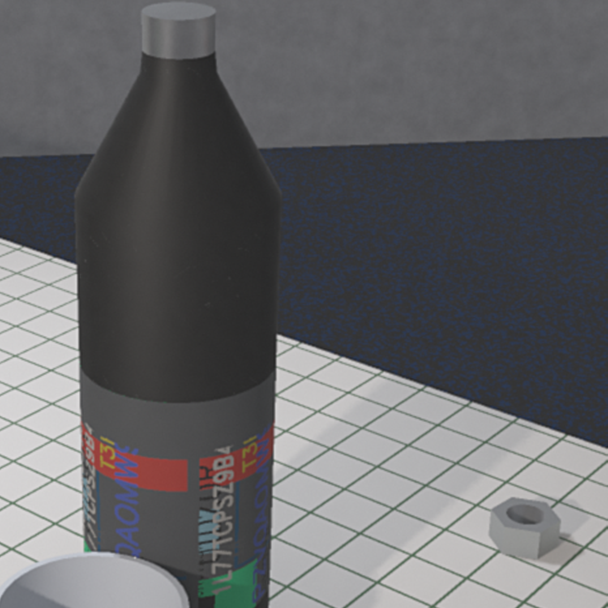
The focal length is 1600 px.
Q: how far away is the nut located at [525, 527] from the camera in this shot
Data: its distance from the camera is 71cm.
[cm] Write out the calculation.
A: Depth = 71.0 cm (from the question)
No estimate is needed, so the answer is 71.0 cm.
